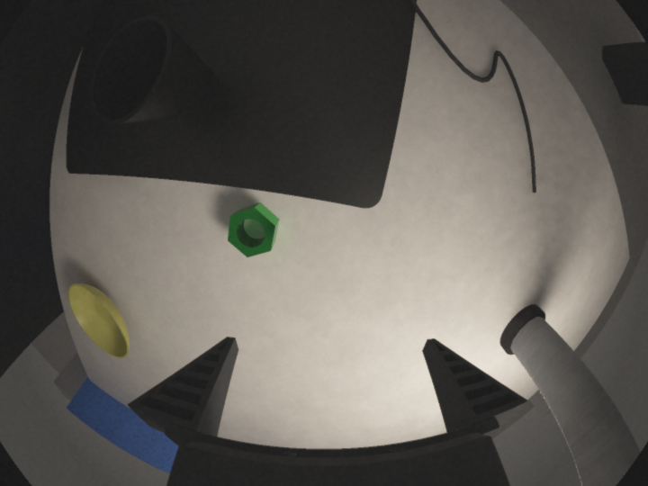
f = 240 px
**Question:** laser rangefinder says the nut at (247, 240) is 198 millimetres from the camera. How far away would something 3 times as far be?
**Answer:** That comes to 594 millimetres.

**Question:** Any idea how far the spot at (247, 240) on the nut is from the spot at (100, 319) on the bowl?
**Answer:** Straight line: 327 millimetres.

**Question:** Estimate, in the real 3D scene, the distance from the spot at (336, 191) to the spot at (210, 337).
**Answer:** It comes to 230 millimetres.

